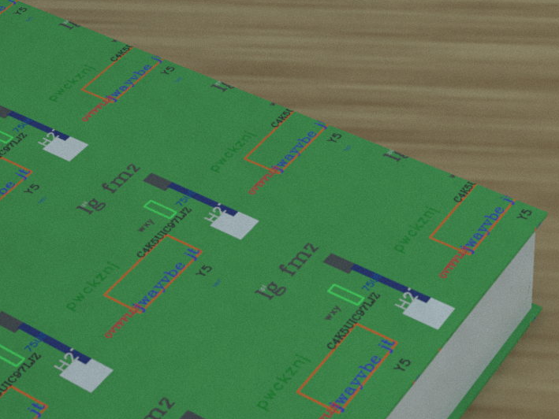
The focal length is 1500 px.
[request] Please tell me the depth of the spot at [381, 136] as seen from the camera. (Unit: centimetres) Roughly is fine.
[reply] 40 cm
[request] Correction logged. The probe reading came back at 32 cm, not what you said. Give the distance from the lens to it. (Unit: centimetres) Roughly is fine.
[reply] 32 cm
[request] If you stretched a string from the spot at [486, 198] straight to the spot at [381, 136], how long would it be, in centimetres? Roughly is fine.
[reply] 6 cm
